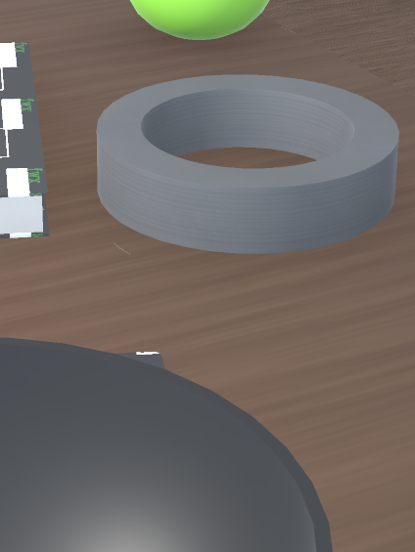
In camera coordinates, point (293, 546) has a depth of 0.309 metres.
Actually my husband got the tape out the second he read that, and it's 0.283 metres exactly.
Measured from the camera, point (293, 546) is 0.283 metres away.
